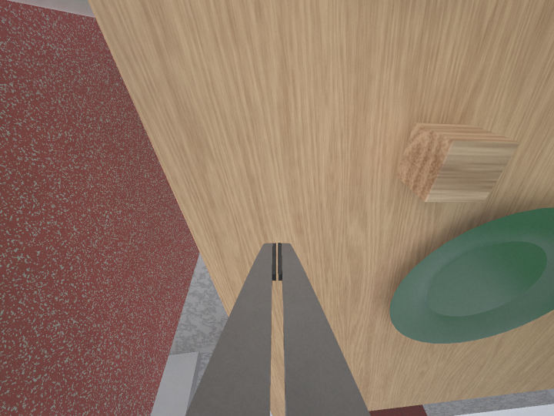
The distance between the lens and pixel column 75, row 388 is 15.6 in.
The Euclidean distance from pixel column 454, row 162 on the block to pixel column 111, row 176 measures 25.4 in.
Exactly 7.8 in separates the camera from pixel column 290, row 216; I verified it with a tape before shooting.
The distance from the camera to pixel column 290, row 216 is 7.8 in.
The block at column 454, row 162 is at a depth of 5.3 in.
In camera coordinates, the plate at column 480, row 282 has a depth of 10.1 in.
